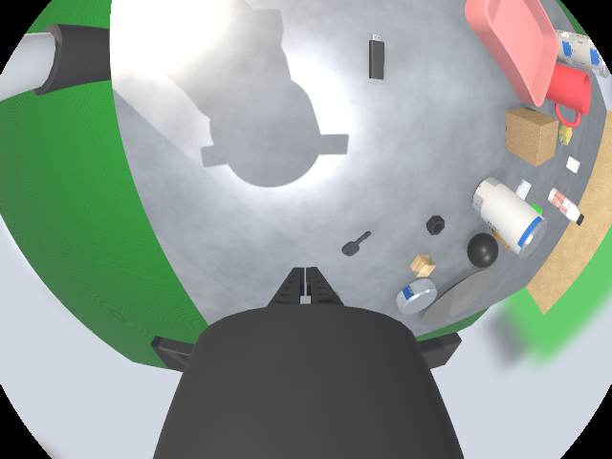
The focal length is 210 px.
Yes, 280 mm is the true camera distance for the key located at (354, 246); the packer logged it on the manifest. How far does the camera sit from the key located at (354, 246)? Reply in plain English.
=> It's 280 mm.
